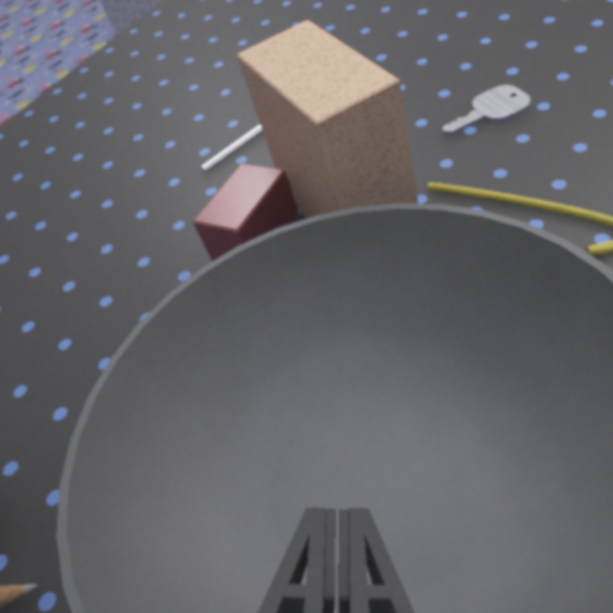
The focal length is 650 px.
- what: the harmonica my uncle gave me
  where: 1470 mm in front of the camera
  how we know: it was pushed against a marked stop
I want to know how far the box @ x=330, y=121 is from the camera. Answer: 242 mm.
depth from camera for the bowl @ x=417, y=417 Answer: 235 mm.
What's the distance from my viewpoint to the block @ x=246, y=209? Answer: 300 mm.
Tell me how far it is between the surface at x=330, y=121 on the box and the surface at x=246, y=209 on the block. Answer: 72 mm.
